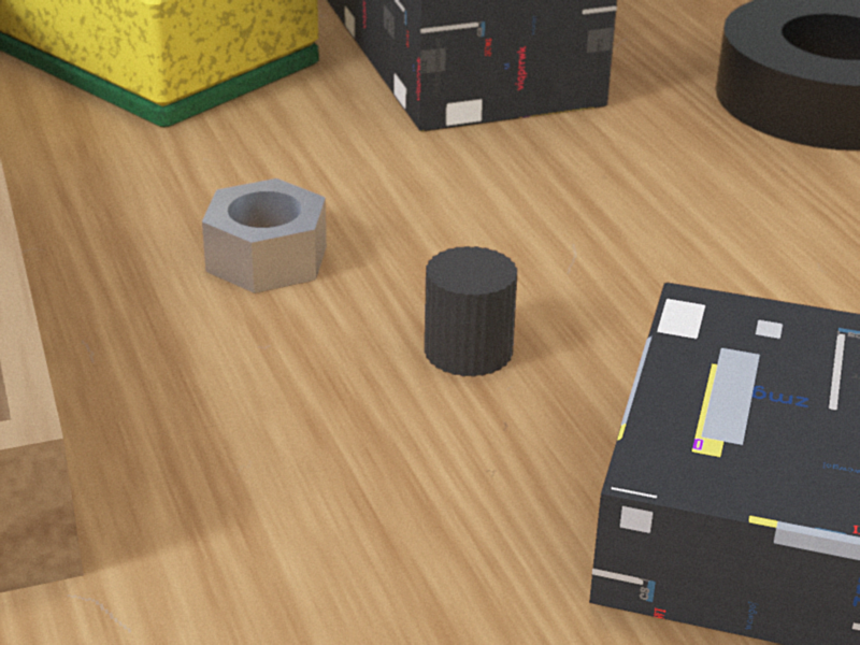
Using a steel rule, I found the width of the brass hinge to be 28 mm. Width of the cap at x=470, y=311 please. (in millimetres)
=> About 19 mm.
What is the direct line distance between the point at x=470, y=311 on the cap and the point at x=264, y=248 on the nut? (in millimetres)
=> About 55 mm.
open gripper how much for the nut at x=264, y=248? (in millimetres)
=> About 28 mm.
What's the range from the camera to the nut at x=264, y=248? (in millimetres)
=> About 338 mm.
